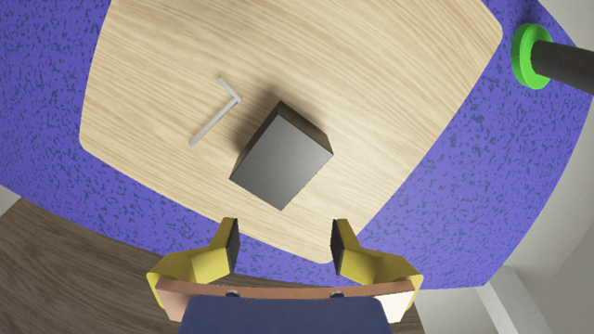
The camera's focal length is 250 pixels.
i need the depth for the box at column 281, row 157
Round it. Looks like 23 centimeters.
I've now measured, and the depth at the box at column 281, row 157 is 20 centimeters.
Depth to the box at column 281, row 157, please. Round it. Using the given value, 20 centimeters.
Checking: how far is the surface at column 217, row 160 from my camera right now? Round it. 25 centimeters.
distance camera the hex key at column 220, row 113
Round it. That's 22 centimeters.
